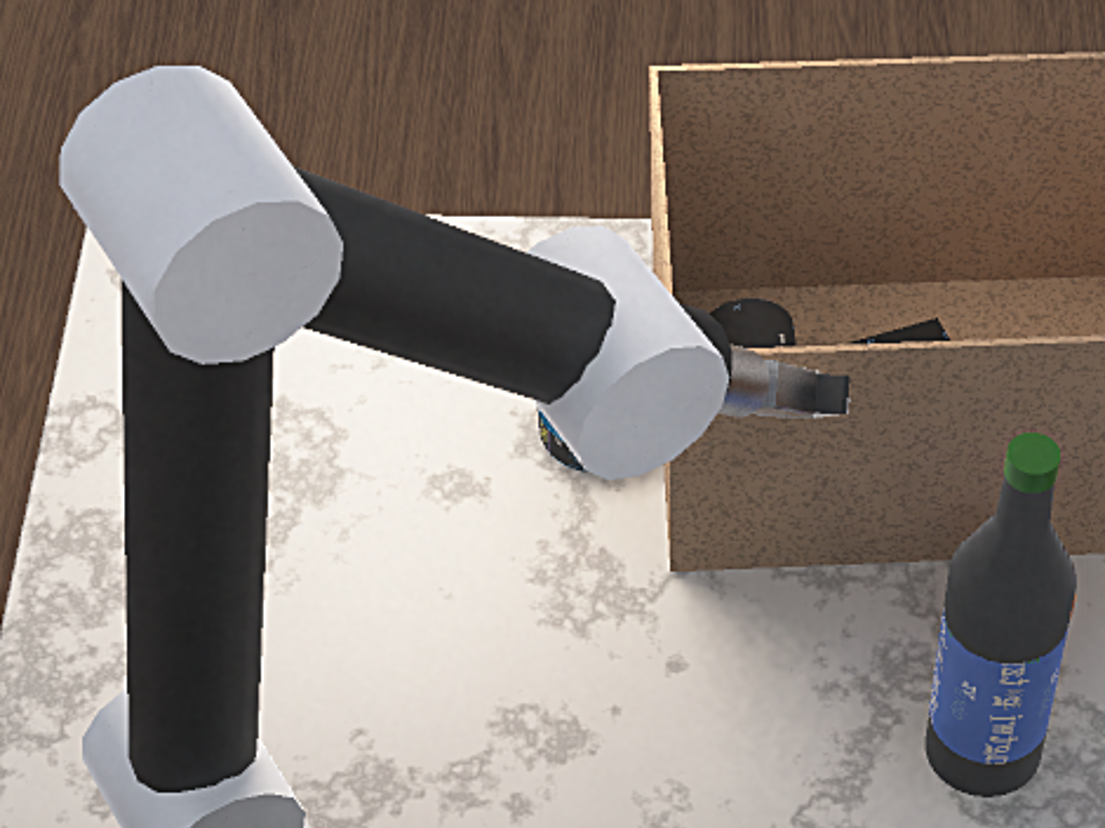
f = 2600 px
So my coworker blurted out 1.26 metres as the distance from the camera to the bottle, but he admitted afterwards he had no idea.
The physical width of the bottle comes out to 0.07 metres.
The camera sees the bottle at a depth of 1.52 metres.
